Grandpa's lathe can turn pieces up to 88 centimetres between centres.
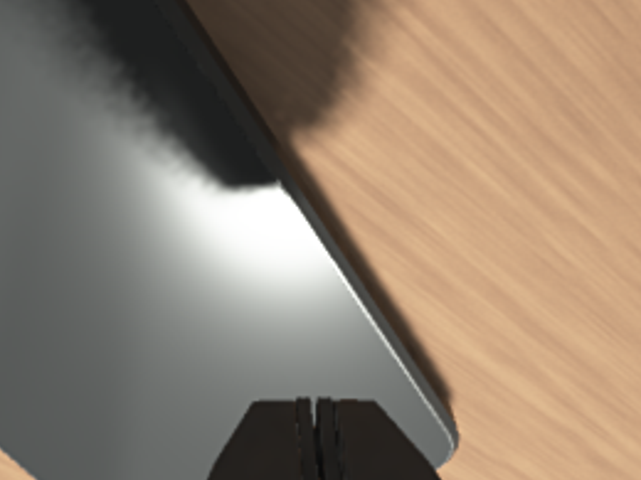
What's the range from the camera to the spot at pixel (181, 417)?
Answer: I'd estimate 16.4 centimetres.
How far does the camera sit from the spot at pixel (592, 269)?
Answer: Around 16.2 centimetres.
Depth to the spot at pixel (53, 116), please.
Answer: 12.2 centimetres.
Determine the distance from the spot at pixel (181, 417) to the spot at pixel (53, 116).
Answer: Around 6.4 centimetres, point to point.
